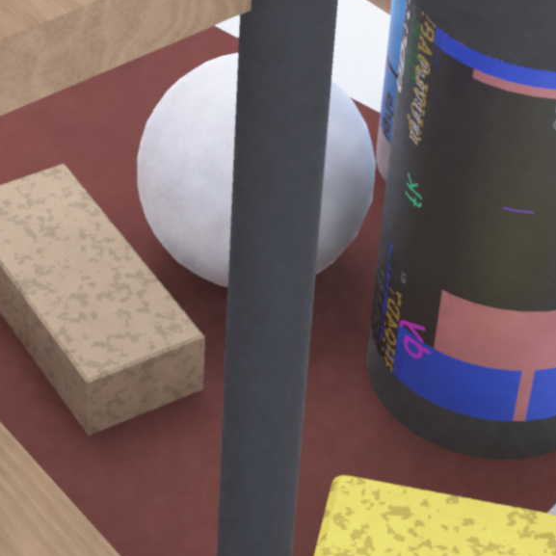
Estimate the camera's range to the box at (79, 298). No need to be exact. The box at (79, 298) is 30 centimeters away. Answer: I'll go with the given 30 centimeters.
